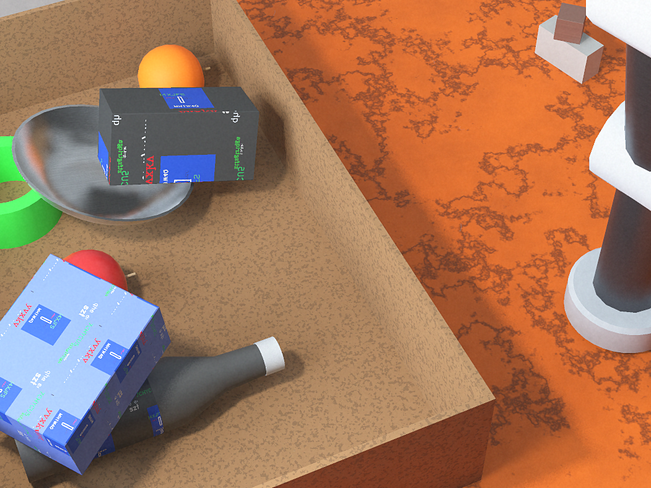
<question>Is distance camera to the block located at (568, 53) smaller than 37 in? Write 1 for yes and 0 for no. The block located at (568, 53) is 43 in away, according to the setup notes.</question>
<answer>0</answer>
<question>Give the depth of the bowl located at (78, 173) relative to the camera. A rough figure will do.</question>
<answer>38 in</answer>
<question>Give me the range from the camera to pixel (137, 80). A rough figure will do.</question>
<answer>43 in</answer>
